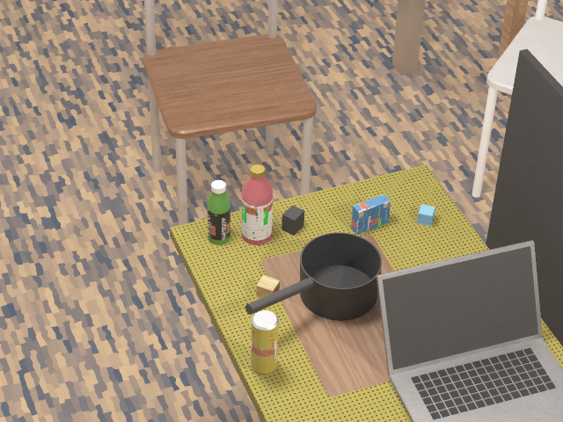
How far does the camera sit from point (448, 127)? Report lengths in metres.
around 4.47m
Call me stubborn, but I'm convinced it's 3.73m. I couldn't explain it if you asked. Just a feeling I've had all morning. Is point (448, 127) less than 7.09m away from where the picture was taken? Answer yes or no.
yes
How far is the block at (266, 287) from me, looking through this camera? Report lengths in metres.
around 2.73m
